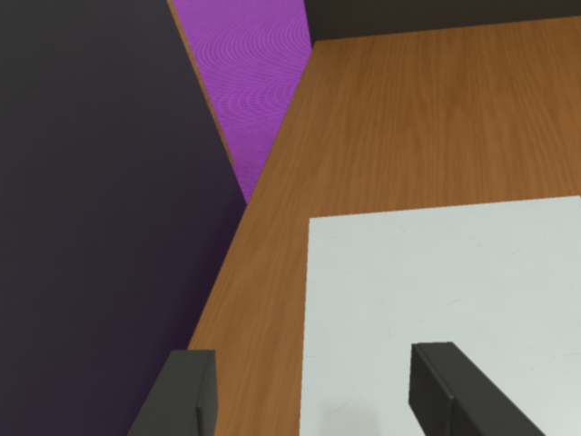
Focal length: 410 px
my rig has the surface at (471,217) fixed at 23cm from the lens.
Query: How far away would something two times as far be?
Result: 46cm.
